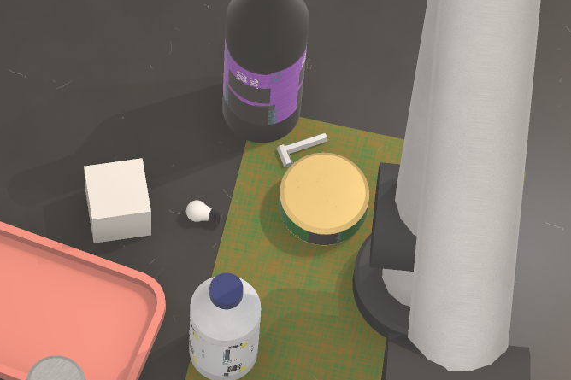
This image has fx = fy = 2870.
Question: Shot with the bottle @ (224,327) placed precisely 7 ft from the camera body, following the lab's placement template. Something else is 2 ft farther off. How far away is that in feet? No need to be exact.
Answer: 9 ft

